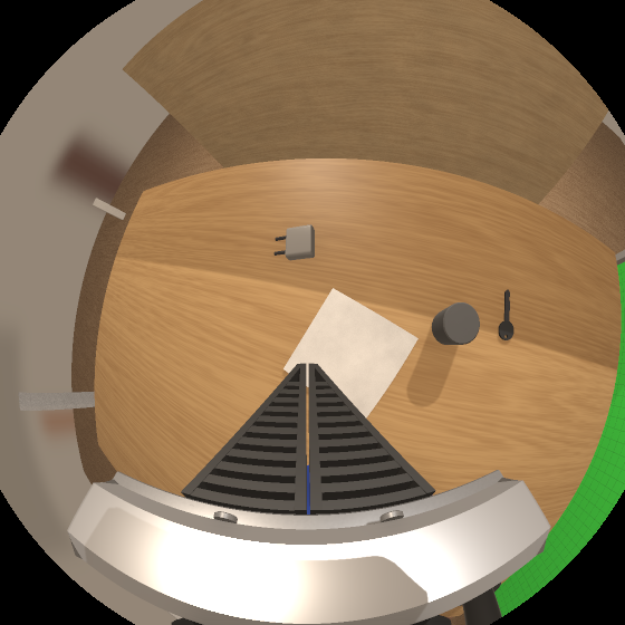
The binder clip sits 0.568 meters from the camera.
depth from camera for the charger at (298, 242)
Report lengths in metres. Approx. 0.235 meters
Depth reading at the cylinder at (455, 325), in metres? Approx. 0.154 meters
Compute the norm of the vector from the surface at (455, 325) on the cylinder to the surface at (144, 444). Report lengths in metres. Approx. 0.524 meters
